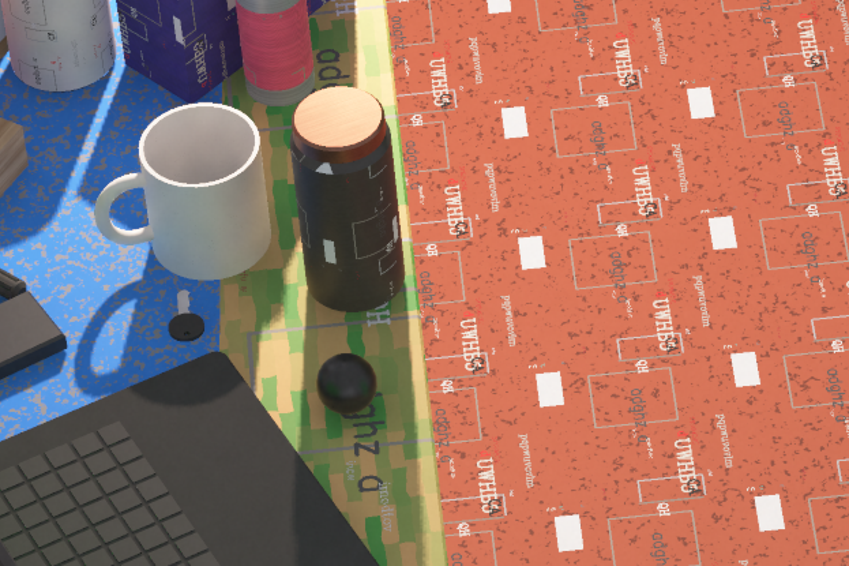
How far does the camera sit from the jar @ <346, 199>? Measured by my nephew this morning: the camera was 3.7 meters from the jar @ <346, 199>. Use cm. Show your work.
Depth ≈ 370.0 cm (your figure)
No estimate is needed, so the answer is 370.0 cm.
